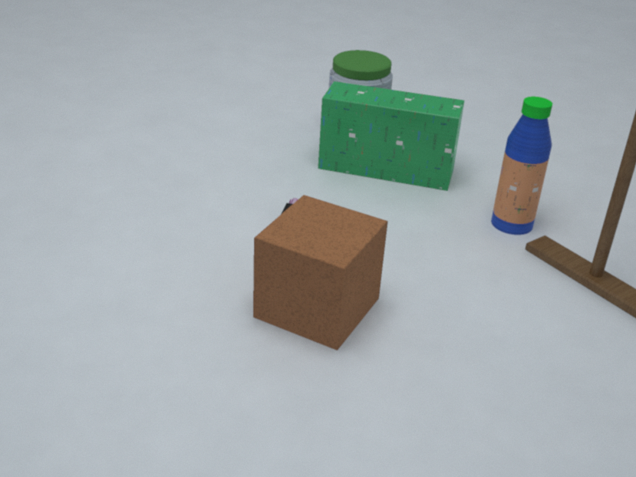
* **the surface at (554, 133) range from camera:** 114.2 cm
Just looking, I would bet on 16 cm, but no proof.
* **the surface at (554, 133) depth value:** 114.2 cm
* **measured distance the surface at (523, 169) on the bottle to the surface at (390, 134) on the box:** 17.7 cm
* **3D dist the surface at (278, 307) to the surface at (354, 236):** 9.7 cm
